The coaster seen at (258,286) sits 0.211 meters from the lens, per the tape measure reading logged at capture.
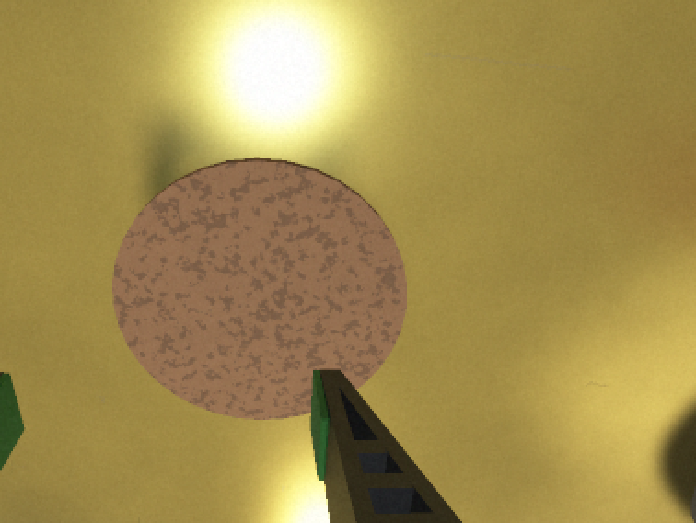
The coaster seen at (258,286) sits 0.211 meters from the camera.
